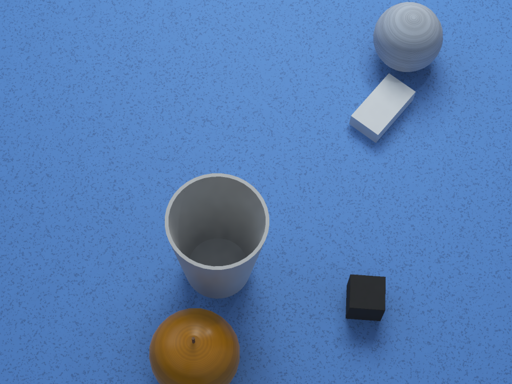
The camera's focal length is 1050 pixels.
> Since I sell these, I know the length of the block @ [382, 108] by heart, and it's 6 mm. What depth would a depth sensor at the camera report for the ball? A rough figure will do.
approximately 98 cm
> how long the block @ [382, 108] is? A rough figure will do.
It looks closer to 6 cm, so I'd double-check that 6 mm.
